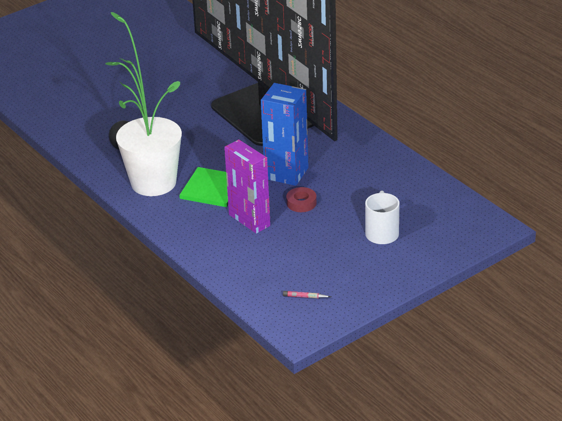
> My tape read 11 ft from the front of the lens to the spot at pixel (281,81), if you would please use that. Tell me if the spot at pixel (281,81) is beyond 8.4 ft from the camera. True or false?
true
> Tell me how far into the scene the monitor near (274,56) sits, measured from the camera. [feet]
11 ft
